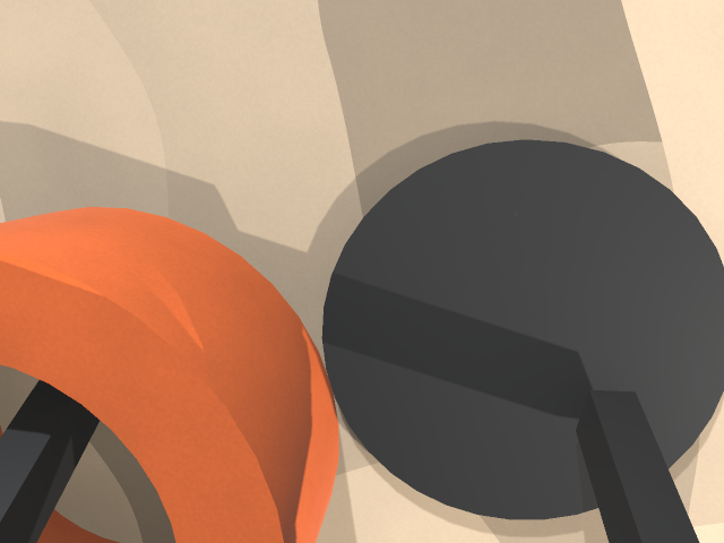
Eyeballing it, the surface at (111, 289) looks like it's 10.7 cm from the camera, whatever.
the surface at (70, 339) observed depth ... 9.7 cm
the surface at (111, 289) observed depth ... 9.7 cm
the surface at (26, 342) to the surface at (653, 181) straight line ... 12.1 cm
